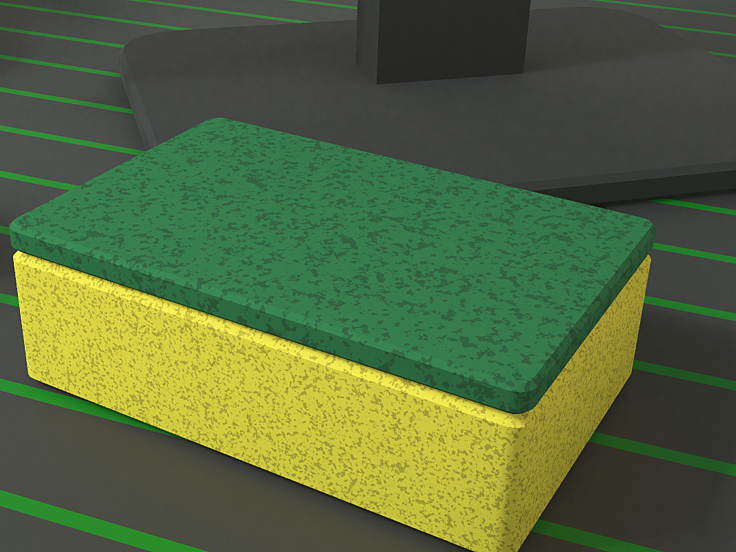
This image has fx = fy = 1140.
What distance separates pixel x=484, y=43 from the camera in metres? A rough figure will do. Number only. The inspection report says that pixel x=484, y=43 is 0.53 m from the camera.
0.53

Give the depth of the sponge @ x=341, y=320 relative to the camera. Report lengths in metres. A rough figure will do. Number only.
0.26

